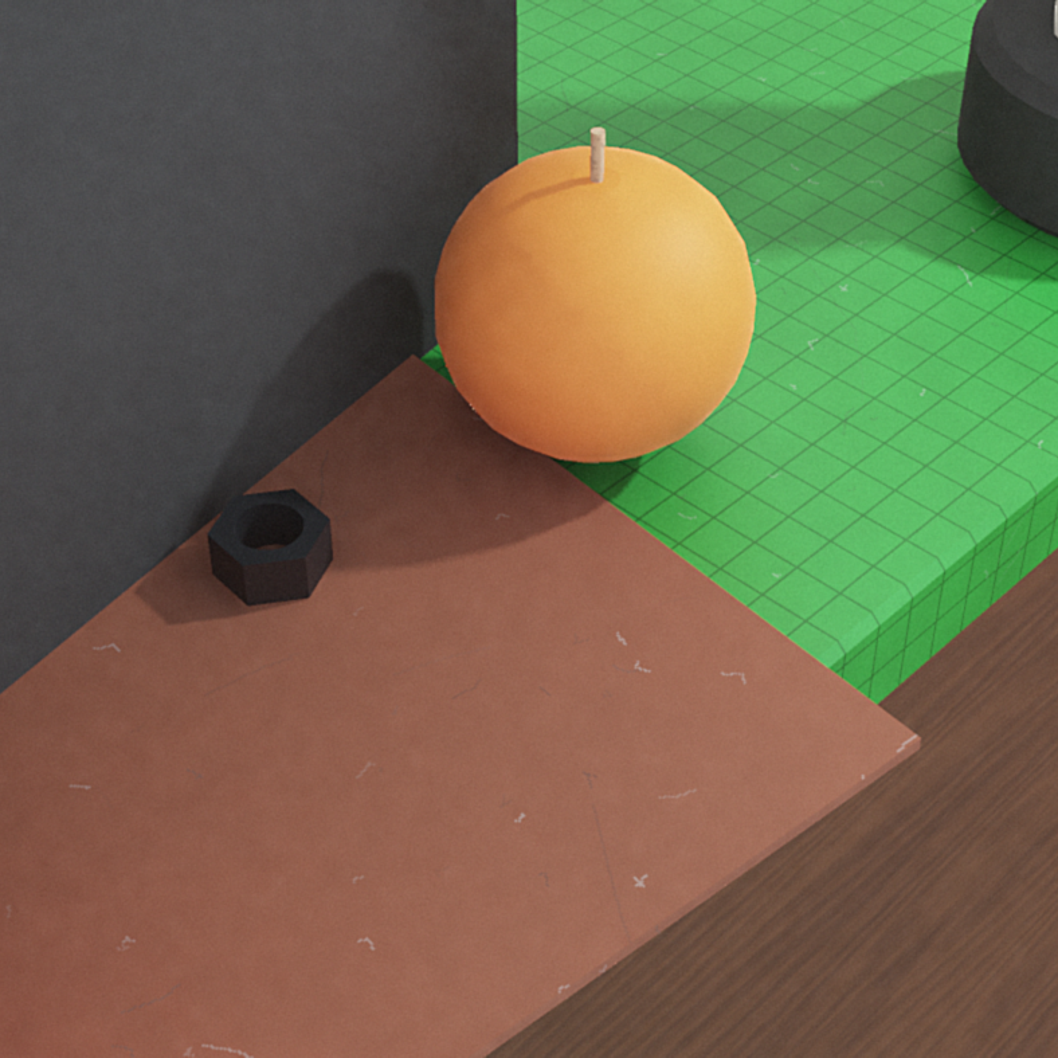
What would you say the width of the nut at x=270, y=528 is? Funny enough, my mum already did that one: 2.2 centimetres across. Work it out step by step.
Real size = 2.2 cm (given)
There's nothing to calculate: the width is 2.2 cm.
